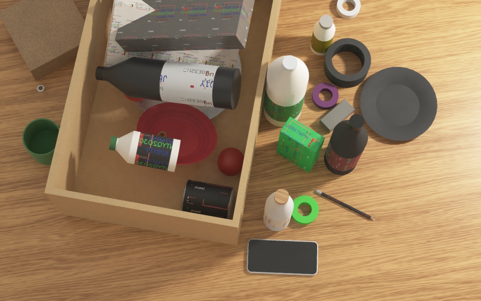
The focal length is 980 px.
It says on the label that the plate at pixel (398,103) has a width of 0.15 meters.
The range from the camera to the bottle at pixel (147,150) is 1.73 meters.
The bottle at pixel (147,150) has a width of 0.06 meters.
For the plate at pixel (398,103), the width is 0.15 meters.
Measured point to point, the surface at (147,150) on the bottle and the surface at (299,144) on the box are 0.27 meters apart.
